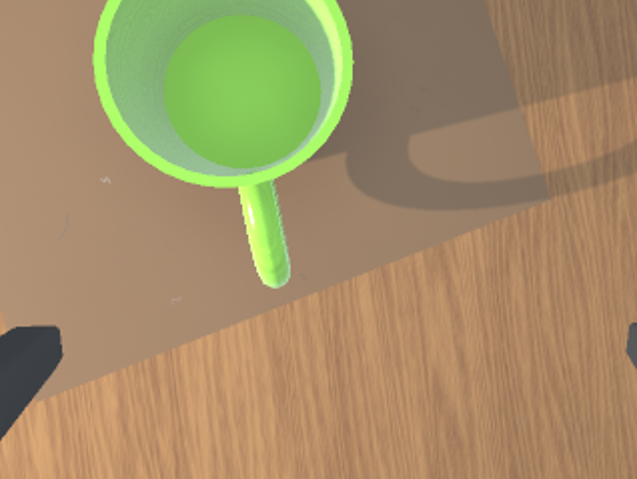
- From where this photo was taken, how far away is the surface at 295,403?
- 10.4 inches
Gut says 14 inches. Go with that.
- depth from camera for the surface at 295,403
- 10.4 inches
